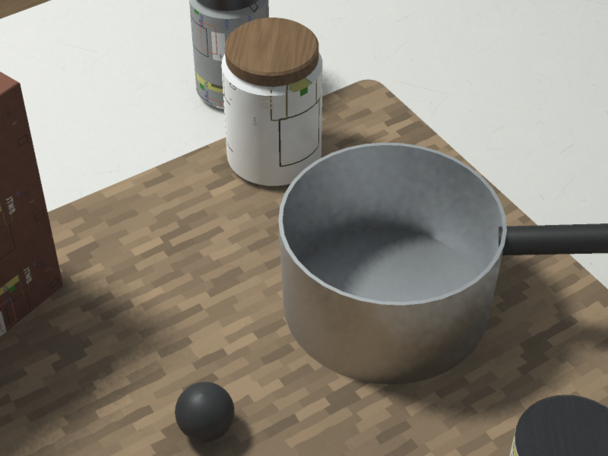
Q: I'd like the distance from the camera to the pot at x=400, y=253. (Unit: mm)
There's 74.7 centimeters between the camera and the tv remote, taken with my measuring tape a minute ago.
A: 1004 millimetres
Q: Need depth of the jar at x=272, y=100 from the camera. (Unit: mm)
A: 988 millimetres
